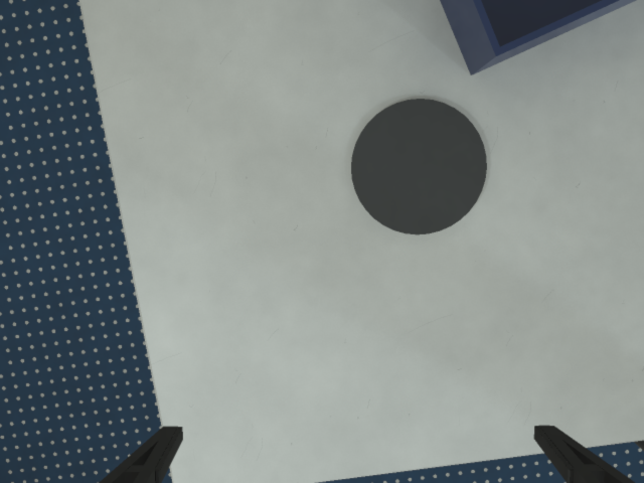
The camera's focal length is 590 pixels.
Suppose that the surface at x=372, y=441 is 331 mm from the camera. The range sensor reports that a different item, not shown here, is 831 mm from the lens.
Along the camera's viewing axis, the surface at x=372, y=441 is 331 mm out.
